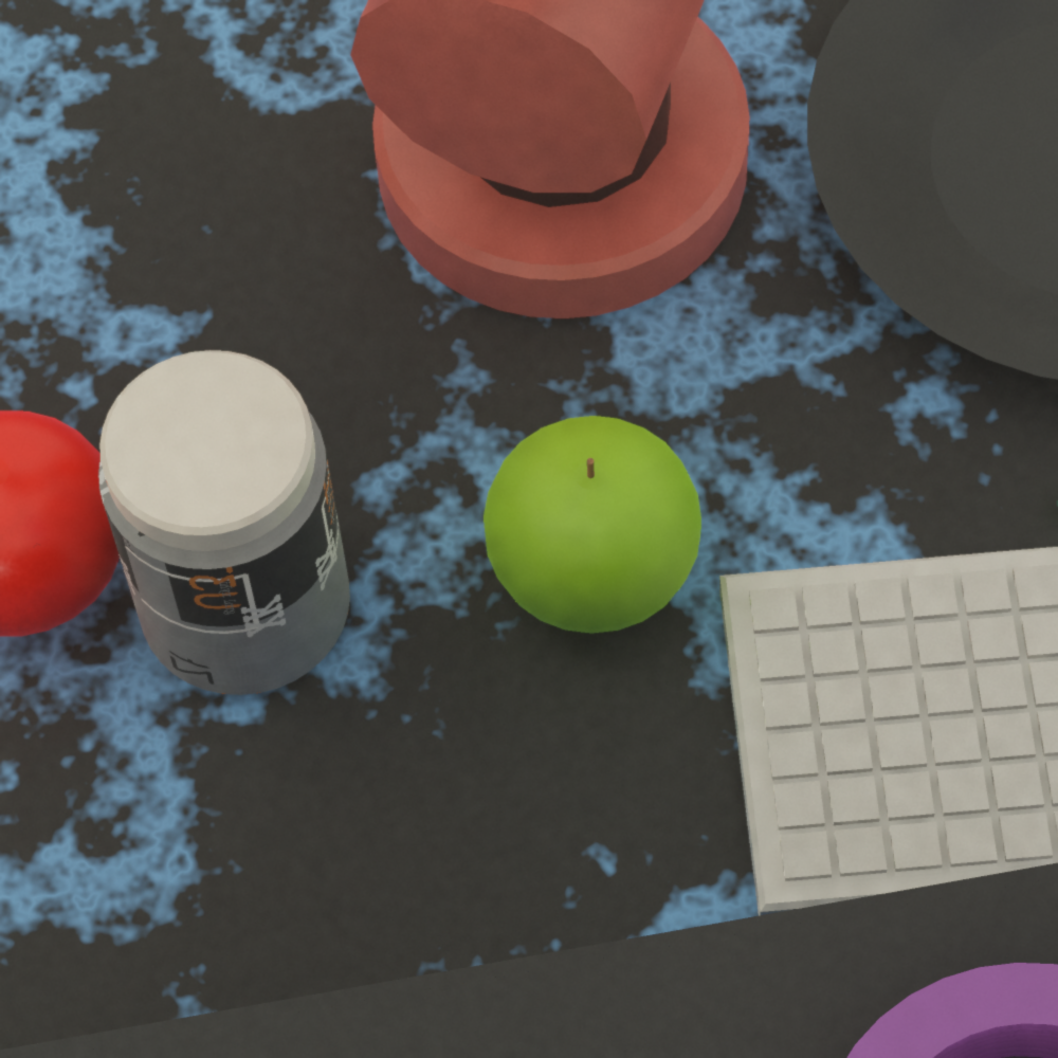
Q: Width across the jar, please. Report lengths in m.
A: 0.075 m
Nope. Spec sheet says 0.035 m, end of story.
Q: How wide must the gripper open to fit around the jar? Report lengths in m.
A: 0.035 m
